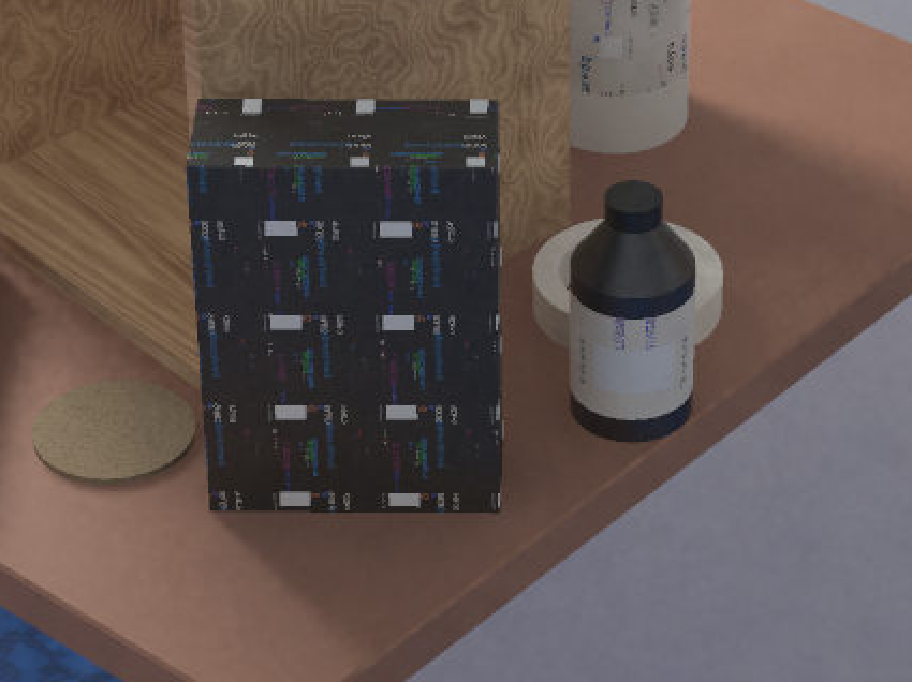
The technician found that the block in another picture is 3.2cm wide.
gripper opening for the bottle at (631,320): 6cm
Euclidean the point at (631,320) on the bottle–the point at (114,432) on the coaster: 28cm
